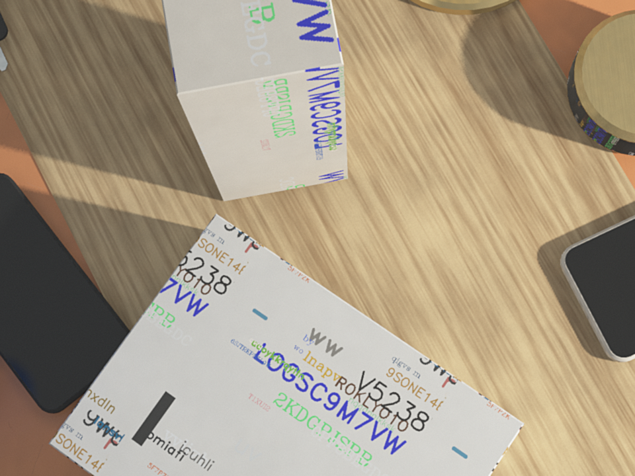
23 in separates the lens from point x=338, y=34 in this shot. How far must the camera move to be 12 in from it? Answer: 11 in
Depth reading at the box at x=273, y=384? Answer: About 20 in
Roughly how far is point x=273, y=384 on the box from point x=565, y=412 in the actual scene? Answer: About 5.1 in
